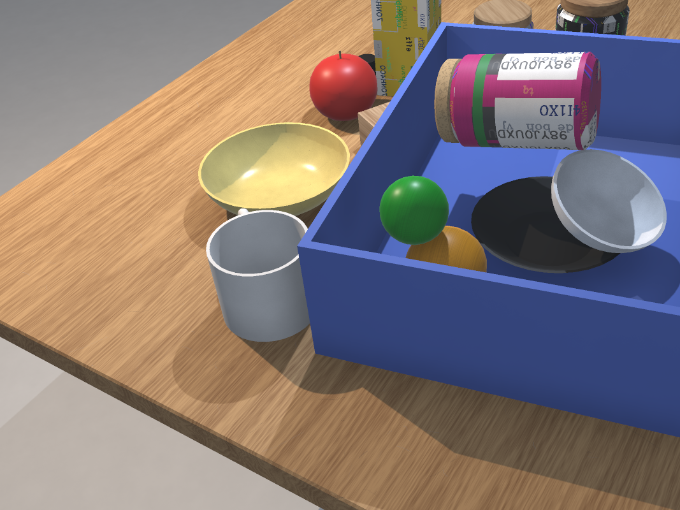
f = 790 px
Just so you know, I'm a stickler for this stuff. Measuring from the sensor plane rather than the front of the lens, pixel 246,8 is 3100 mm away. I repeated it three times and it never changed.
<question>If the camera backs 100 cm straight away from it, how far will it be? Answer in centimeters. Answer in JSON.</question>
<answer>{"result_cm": 410}</answer>
